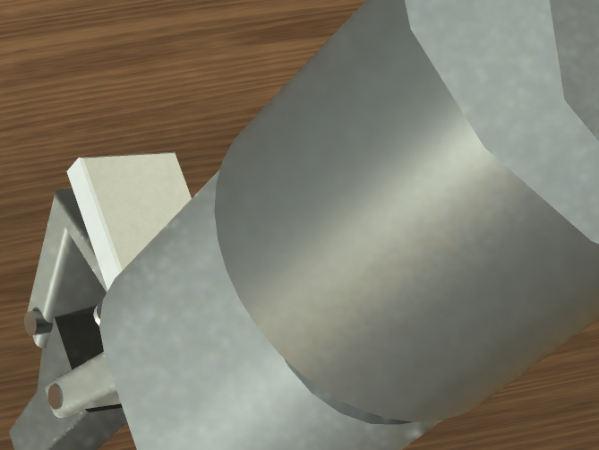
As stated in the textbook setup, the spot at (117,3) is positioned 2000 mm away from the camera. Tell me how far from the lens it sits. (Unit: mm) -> 2000
